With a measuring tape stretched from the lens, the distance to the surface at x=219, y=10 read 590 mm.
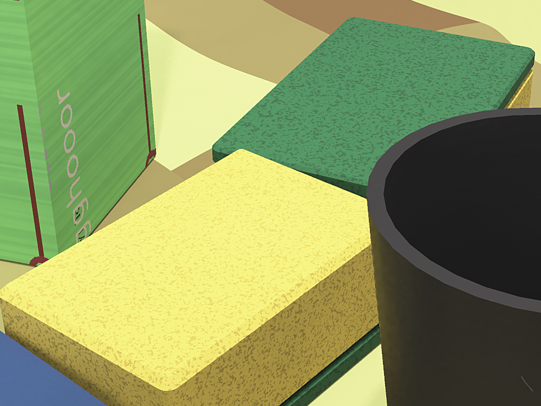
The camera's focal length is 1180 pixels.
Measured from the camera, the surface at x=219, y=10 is 590 mm away.
